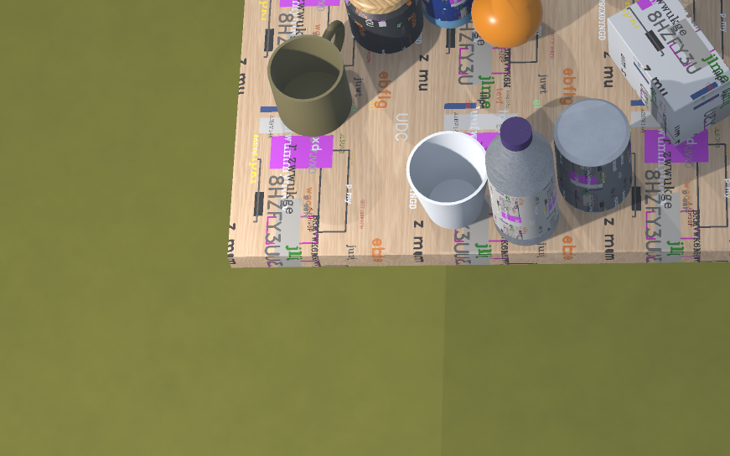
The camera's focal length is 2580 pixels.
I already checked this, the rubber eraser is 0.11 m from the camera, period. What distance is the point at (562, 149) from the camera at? 2.47 m
